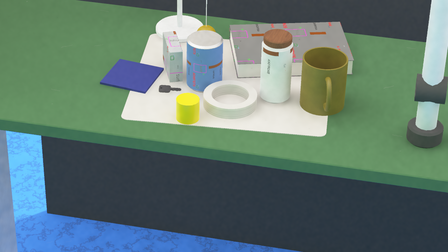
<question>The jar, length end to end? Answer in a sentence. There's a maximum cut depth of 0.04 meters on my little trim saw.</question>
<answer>It's about 0.15 meters long.</answer>
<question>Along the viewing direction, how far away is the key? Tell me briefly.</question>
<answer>Roughly 2.44 meters.</answer>
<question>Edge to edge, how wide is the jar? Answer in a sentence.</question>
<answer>It's about 0.06 meters across.</answer>
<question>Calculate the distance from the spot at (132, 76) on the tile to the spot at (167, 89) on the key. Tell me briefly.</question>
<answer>Looks like 0.09 meters.</answer>
